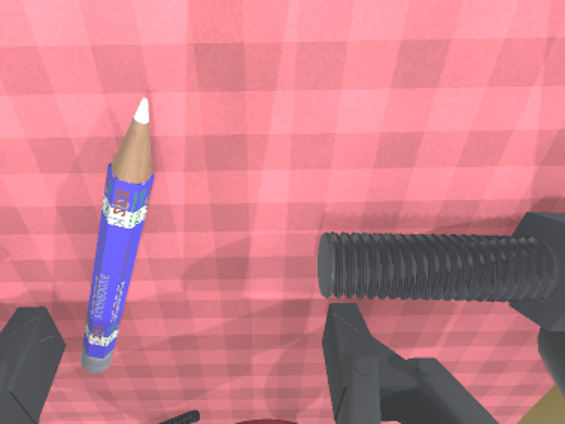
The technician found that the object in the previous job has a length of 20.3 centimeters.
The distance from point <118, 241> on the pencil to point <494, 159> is 8.7 centimeters.
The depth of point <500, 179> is 10.3 centimeters.
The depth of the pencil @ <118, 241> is 9.6 centimeters.
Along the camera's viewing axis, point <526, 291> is 10 centimeters out.
